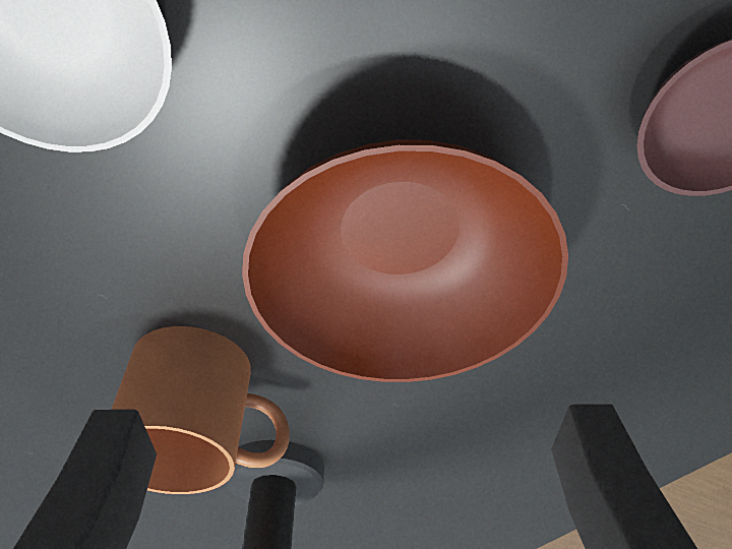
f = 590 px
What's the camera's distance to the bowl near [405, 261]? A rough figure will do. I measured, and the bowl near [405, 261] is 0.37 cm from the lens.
That 0.37 cm doesn't fit this picture. I'd estimate 0.37 metres.

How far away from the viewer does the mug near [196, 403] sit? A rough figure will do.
Around 0.37 metres

